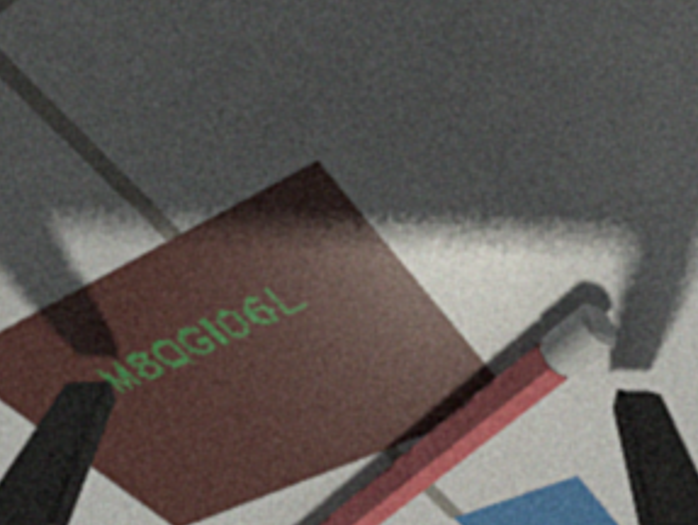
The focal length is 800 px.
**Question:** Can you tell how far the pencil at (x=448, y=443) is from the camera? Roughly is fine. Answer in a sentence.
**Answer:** The camera is 6 in from the pencil at (x=448, y=443).

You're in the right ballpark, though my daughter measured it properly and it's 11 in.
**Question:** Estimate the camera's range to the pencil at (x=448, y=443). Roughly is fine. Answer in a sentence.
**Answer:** The depth is 11 in.

